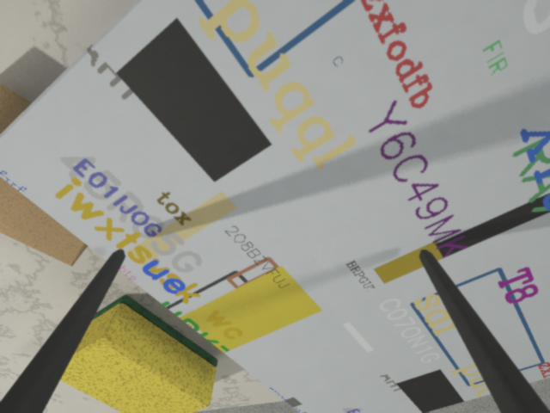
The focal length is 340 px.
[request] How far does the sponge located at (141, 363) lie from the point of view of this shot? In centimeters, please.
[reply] 21 cm
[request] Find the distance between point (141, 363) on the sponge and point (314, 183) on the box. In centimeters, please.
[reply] 18.2 cm
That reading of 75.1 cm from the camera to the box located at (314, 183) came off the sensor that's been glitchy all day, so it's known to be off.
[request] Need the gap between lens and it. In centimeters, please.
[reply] 9.4 cm
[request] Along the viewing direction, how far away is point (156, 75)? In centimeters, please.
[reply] 7.9 cm
